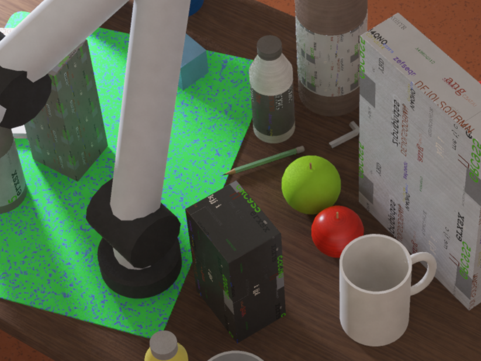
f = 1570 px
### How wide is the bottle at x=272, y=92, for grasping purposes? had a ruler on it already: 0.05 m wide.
0.05 m

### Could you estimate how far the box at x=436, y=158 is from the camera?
about 1.61 m

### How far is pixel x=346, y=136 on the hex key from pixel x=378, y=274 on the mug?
about 0.22 m

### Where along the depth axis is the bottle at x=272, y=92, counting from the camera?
about 1.84 m

